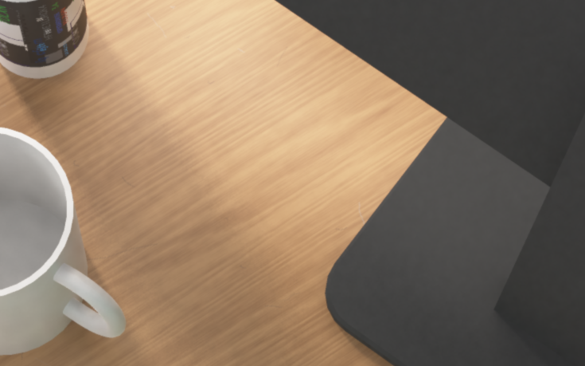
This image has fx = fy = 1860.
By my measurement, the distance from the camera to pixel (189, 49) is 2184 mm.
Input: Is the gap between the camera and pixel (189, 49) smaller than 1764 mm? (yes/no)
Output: no
